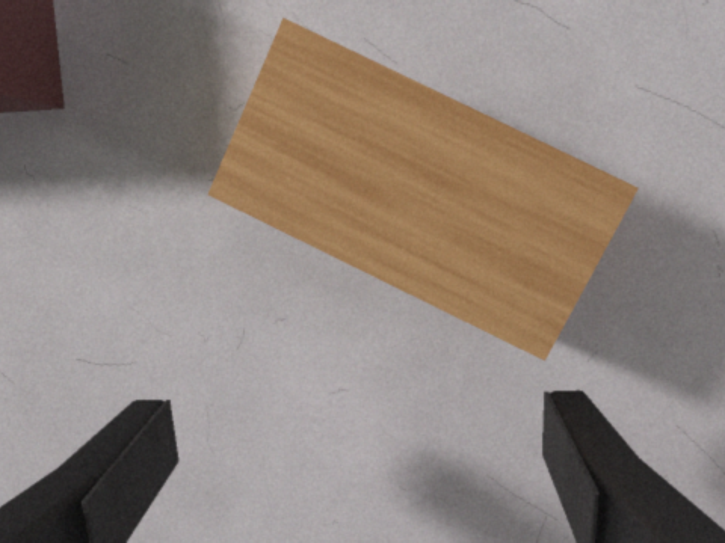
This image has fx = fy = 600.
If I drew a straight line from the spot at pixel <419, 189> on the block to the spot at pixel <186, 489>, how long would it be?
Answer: About 91 mm
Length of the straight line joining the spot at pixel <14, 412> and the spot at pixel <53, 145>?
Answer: About 63 mm
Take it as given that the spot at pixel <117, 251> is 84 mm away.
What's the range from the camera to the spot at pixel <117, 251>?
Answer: 84 mm
